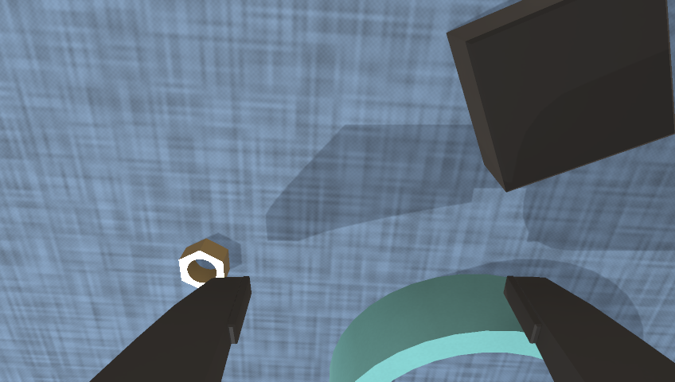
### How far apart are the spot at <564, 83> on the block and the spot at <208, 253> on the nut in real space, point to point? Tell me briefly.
approx 10cm

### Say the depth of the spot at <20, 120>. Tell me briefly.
11cm.

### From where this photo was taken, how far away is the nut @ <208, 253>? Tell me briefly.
Its depth is about 12cm.

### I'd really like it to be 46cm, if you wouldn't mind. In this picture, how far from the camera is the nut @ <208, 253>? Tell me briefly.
The nut @ <208, 253> sits about 12cm away.

